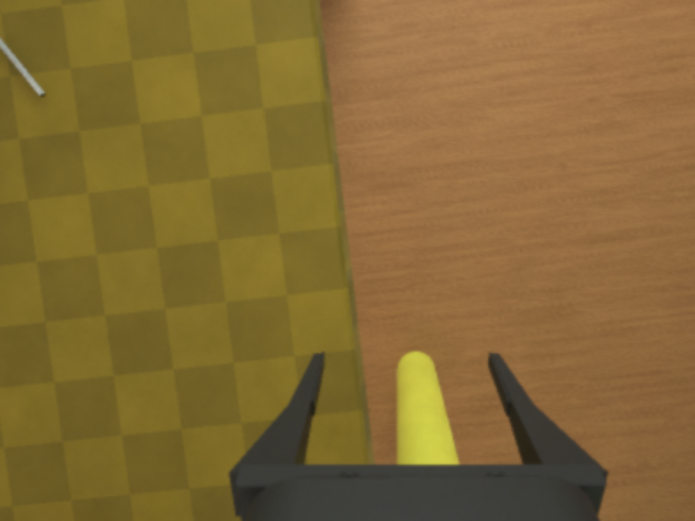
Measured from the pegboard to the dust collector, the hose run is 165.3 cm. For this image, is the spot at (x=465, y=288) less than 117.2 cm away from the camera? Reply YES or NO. YES
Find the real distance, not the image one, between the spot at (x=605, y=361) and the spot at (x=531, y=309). 21.4 cm
